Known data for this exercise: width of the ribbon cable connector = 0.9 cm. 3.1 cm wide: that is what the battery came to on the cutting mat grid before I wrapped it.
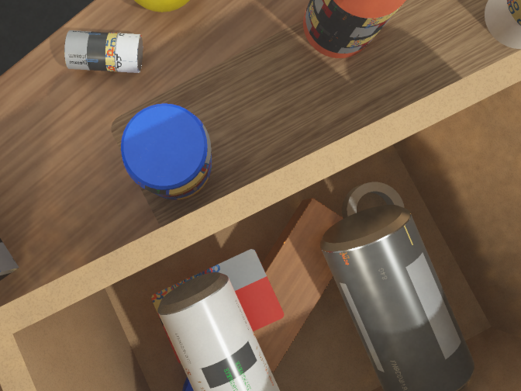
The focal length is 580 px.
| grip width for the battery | 3.1 cm |
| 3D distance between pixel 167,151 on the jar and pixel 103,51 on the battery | 14.9 cm |
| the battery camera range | 47.9 cm |
